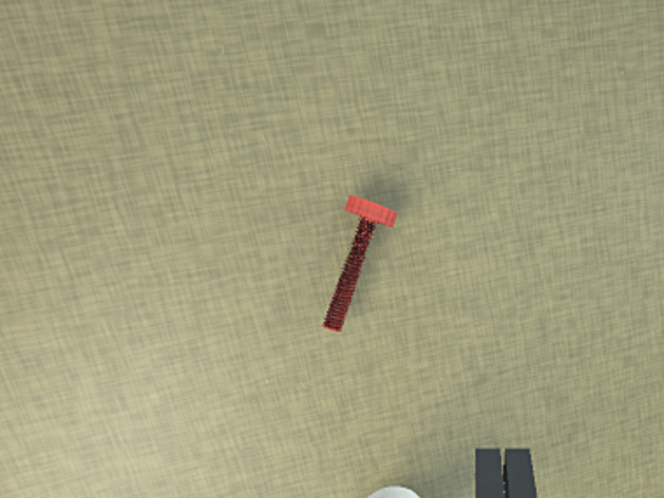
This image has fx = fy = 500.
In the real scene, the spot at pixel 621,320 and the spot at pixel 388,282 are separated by 167 millimeters, point to point.
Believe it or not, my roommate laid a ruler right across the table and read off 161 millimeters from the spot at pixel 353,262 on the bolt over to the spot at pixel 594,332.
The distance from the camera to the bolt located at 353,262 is 269 millimeters.
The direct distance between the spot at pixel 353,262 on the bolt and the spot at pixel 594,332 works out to 161 millimeters.
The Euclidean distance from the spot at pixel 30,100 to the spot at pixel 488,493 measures 277 millimeters.
